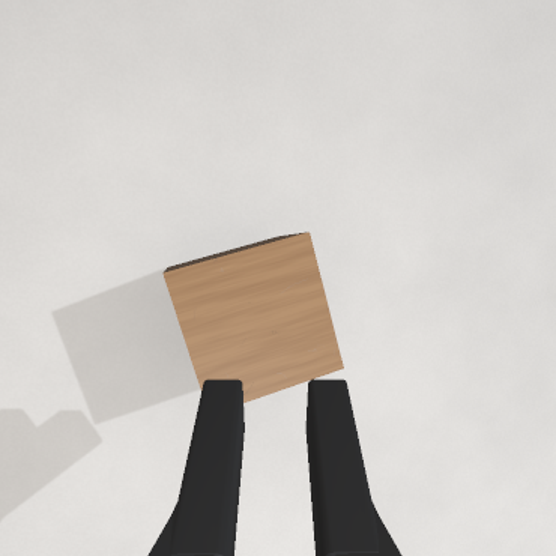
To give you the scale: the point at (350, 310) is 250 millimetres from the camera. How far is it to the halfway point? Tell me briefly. That would be 125 millimetres.
